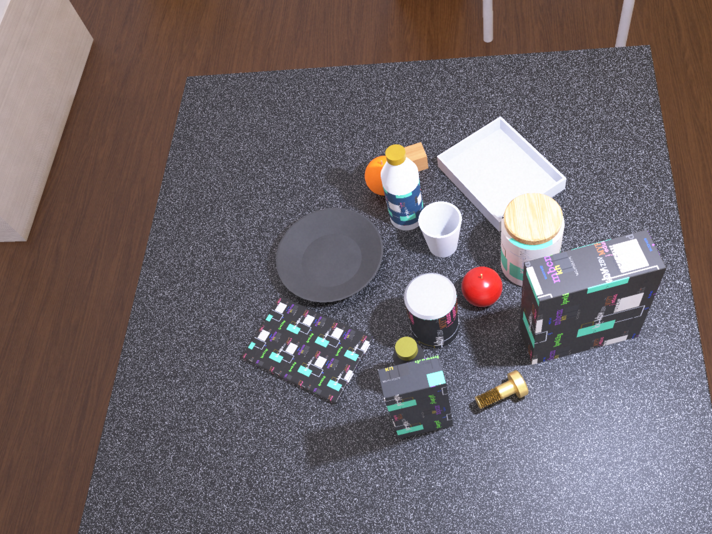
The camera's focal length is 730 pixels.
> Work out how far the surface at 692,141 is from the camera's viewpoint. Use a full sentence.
The surface at 692,141 has a depth from the camera of 192.2 cm.
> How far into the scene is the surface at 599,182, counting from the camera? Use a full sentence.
The camera is separated from the surface at 599,182 by 120.6 cm.
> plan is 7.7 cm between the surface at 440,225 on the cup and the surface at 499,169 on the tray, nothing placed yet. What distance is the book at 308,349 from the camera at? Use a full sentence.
The camera is separated from the book at 308,349 by 113.4 cm.
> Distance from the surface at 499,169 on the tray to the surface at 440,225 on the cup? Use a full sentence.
A string stretched from the surface at 440,225 on the cup to the surface at 499,169 on the tray would measure 15.7 cm.
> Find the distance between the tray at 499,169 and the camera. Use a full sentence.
Relative to the camera, the tray at 499,169 sits at a depth of 124.7 cm.
